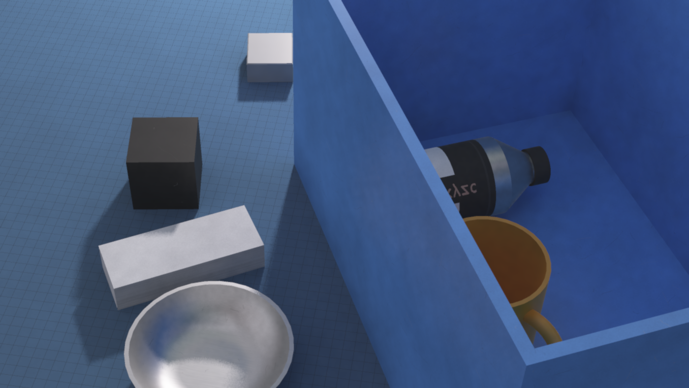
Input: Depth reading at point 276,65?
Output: 38 inches.
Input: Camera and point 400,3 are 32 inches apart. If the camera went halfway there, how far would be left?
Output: 16 inches.
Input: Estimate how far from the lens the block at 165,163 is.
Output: 33 inches.
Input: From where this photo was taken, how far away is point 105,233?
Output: 33 inches.
